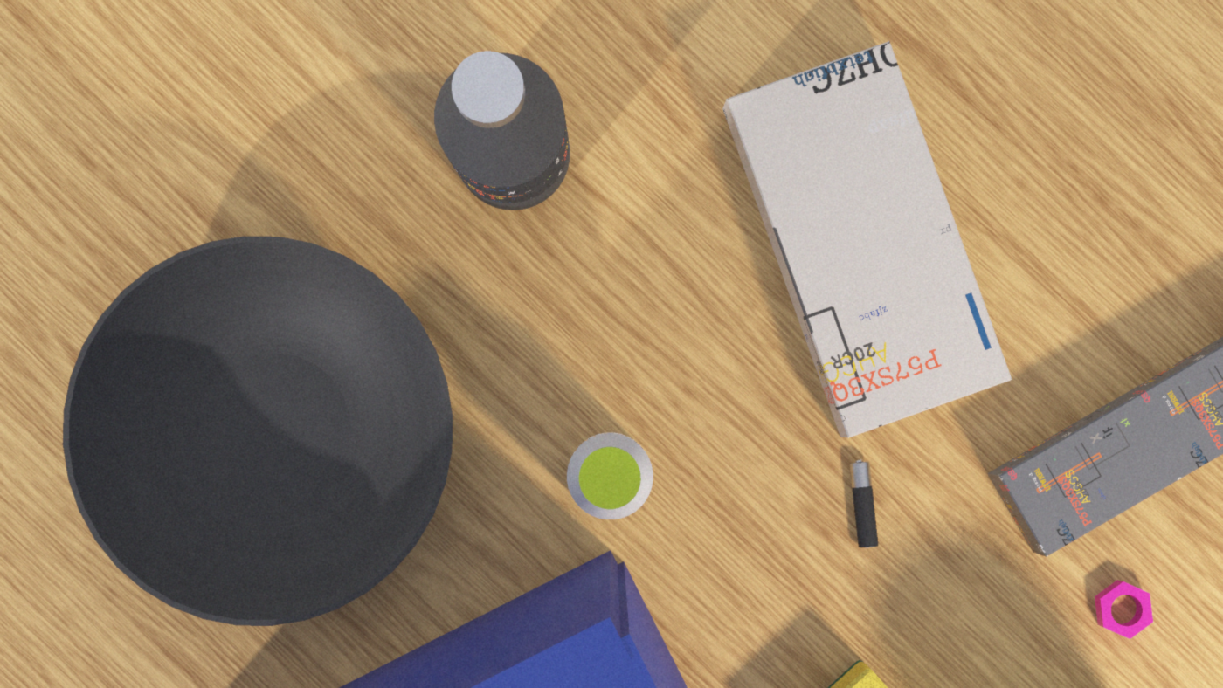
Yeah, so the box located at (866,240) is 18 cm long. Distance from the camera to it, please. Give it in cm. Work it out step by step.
Actual size ≈ 18.0 cm (from the question)
Endpoints: (805, 71), (926, 410)
Size in the image = √((926 - 805)² + (410 - 71)²) = 360 px
Focal length ≈ 2160 px
Distance = focal length · actual size / size in the image = 2160 · 18.0 / 360 = 108.0 cm
